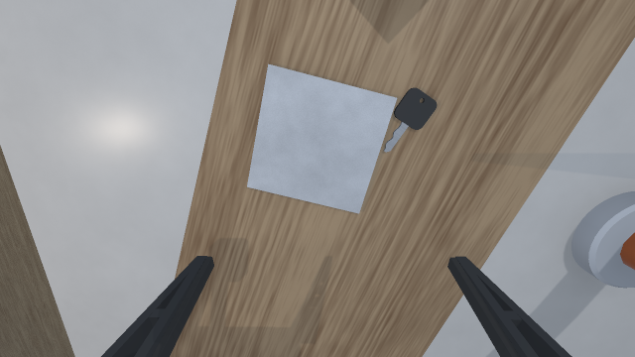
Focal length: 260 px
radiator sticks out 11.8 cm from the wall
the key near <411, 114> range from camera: 21.3 cm
